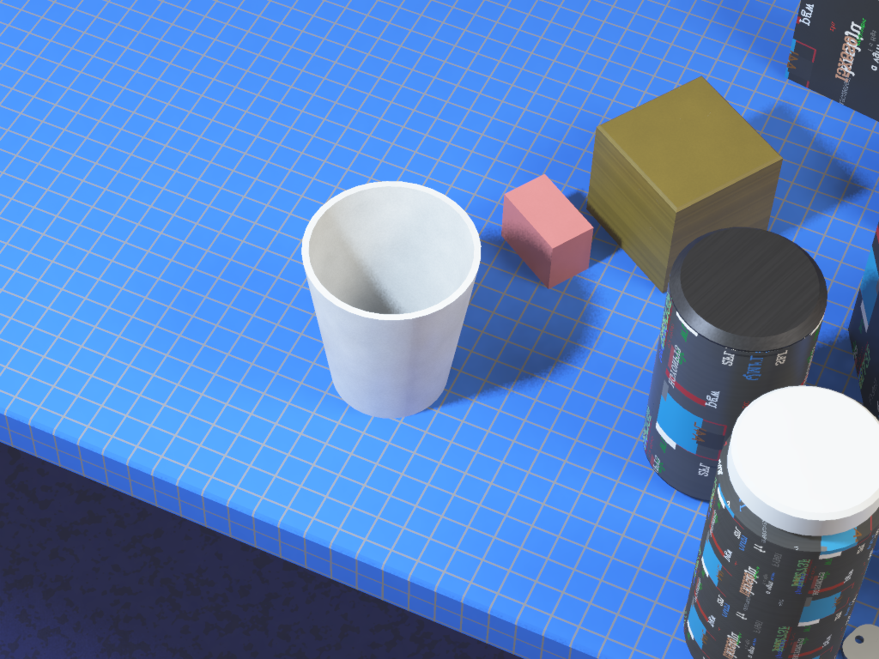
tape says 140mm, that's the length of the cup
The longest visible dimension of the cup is 140mm.
